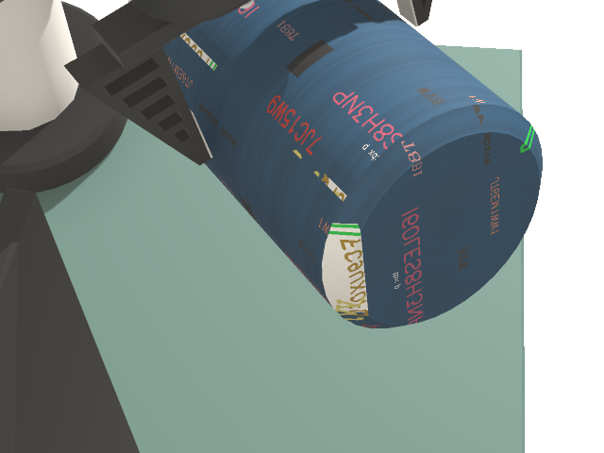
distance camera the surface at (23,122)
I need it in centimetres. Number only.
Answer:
81.3
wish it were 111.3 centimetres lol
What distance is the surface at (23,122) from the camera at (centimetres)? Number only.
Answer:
81.3
